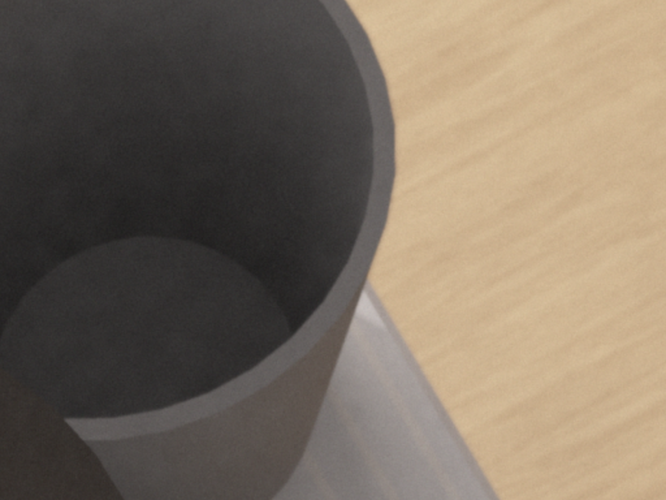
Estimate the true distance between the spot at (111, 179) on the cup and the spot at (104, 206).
0.3 in.
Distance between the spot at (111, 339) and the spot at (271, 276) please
1.1 in.
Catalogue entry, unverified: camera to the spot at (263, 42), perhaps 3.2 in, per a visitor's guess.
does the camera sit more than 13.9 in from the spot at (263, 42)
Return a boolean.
True
